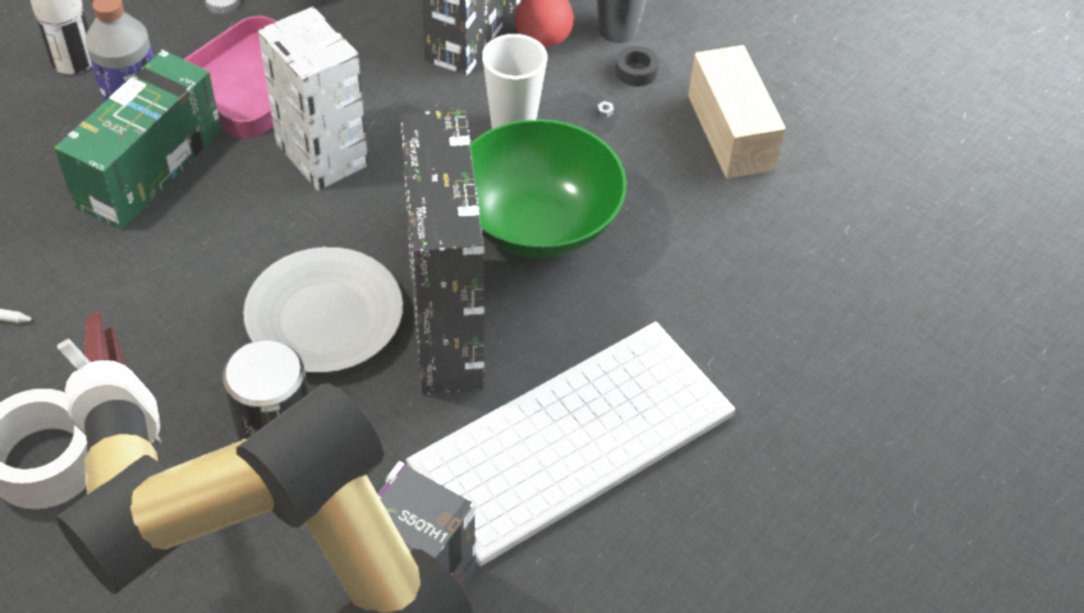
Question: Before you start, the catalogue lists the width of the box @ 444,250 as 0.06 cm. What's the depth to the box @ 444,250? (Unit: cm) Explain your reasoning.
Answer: 0.06 cm can't be right, so I'll go by the picture.
True span: about 6.4 cm
Opposite edges: (409, 254), (482, 249)
Span in pixels = sqrt((482 - 409)^2 + (254 - 249)^2) = 73 px
Focal length: about 1430 px
Depth = focal length * true span / span in pixels = 1430 * 6.4 / 73 = 125.4 cm
